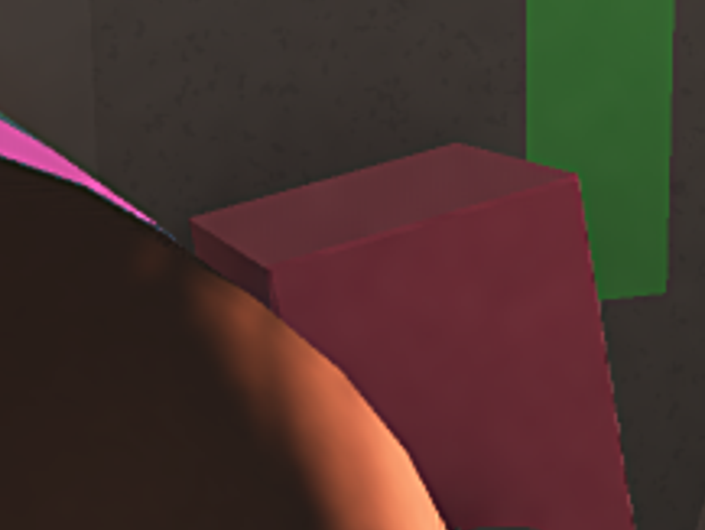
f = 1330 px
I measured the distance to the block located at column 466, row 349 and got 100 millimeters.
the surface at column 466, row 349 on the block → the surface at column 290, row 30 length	31 millimeters
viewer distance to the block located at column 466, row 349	100 millimeters
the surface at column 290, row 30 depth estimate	111 millimeters
